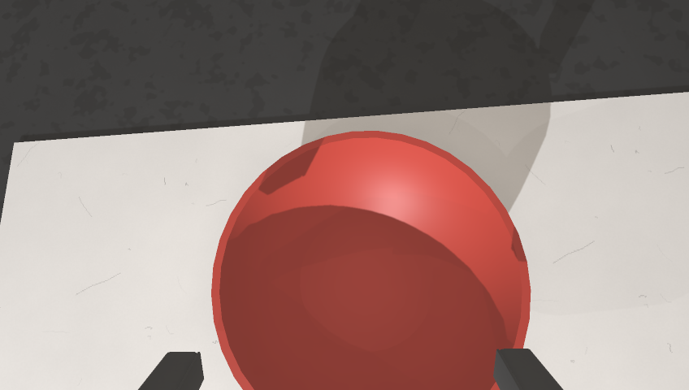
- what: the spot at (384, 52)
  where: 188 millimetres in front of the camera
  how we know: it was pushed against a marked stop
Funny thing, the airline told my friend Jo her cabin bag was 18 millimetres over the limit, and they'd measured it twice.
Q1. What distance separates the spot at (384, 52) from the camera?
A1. 188 millimetres.

